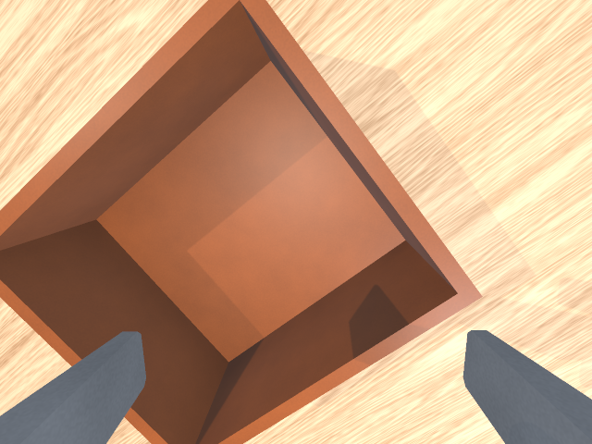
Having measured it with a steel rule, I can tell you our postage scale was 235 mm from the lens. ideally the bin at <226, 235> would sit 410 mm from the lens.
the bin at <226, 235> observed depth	199 mm
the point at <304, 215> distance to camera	193 mm
